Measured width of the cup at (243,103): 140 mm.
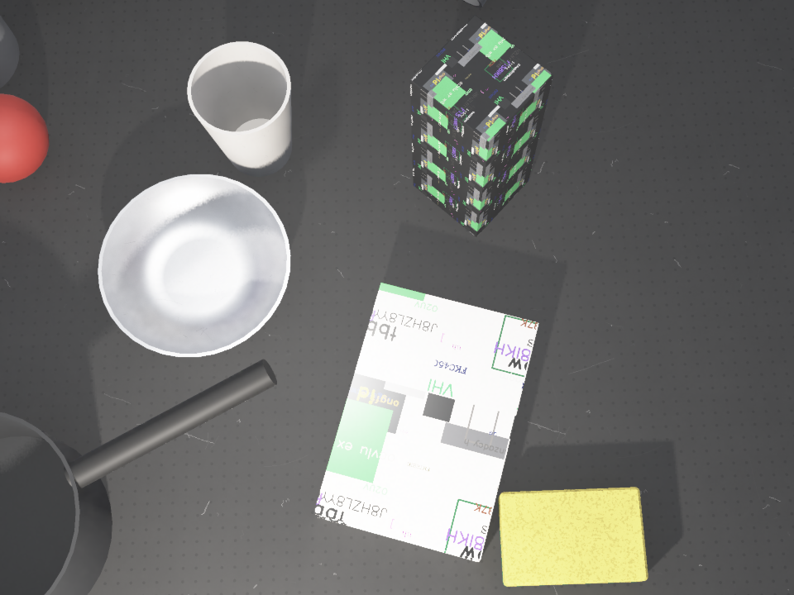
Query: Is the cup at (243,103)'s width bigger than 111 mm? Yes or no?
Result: Yes
